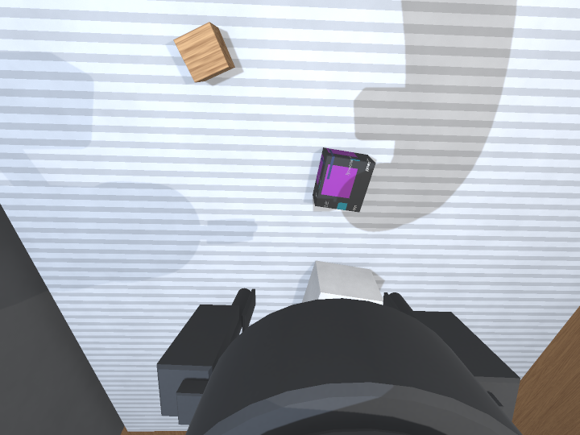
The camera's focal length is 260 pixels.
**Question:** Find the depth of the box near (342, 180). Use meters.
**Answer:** 0.333 m

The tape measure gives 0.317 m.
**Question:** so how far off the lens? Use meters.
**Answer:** 0.317 m

